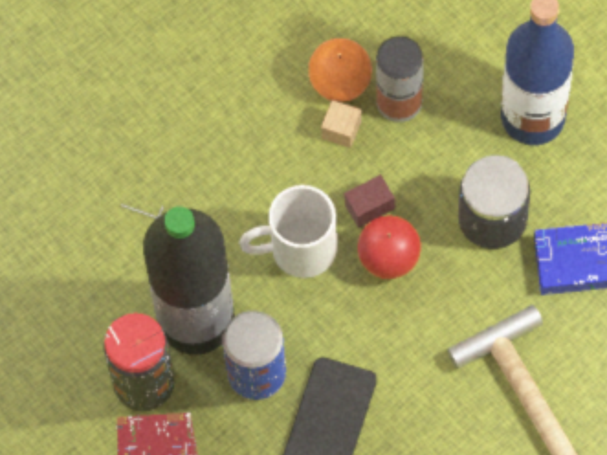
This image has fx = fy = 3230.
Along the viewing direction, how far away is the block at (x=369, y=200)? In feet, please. 12.1
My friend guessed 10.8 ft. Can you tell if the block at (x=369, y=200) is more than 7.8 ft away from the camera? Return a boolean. true
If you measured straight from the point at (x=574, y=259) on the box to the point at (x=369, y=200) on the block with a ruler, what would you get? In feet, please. 0.8
